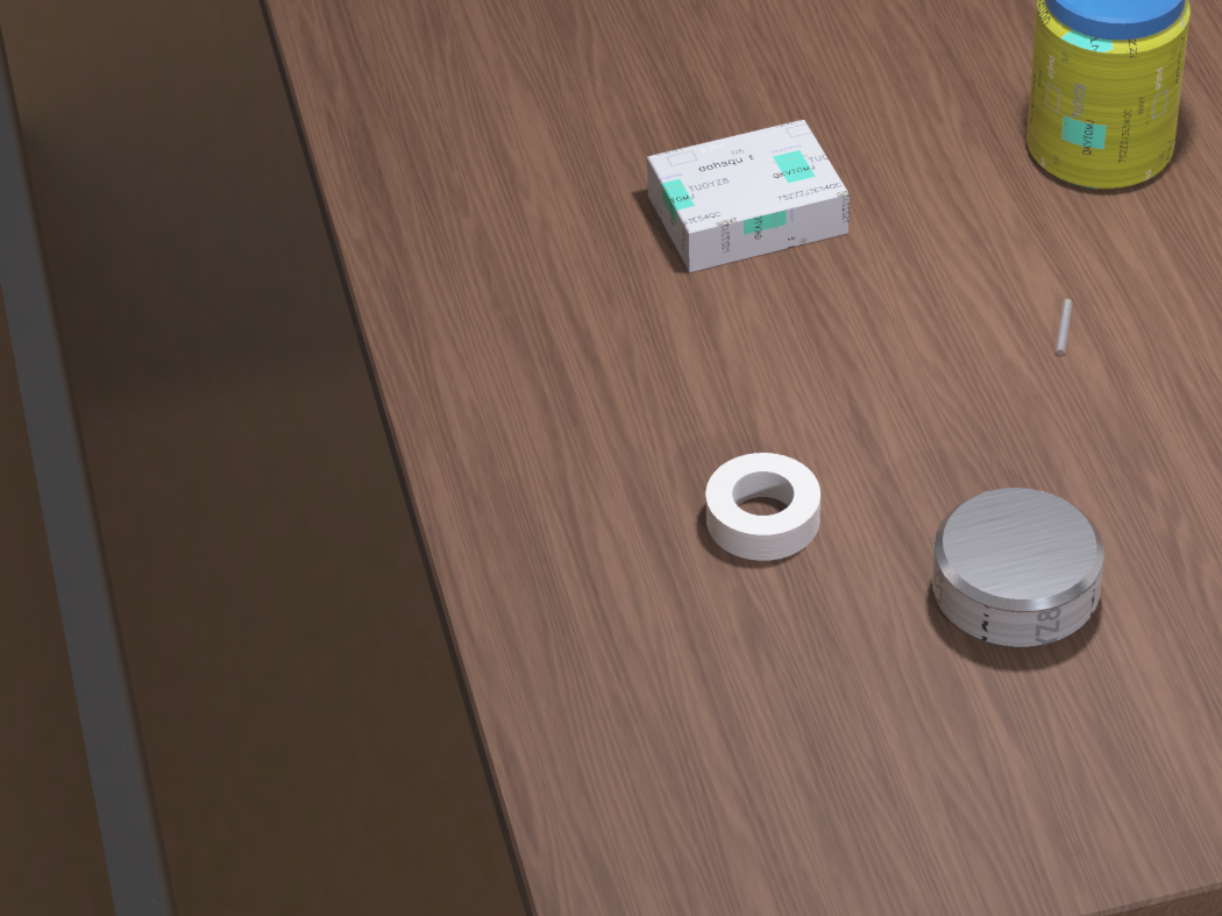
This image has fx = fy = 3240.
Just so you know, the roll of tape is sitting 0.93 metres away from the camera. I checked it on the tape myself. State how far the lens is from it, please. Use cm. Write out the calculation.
Distance = 93.0 cm (as stated)
No estimate is needed, so the answer is 93.0 cm.
